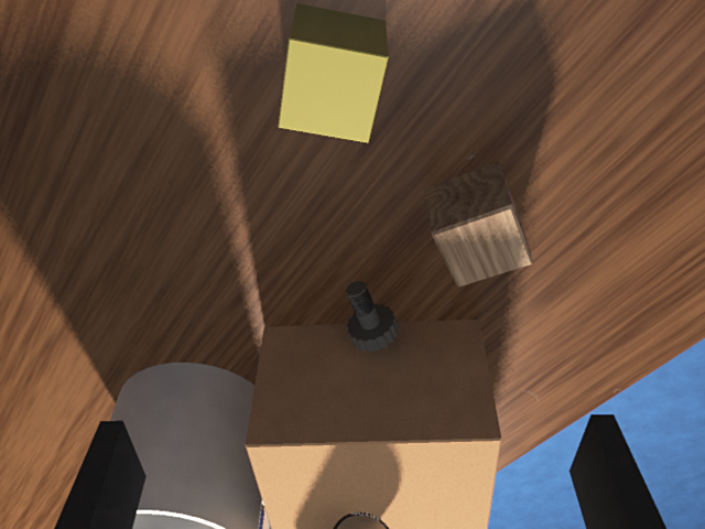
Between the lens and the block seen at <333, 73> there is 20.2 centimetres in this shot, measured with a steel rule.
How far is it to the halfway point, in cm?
10.1 cm

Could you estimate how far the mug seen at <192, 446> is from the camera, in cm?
30.8 cm

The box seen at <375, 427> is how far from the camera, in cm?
27.5 cm

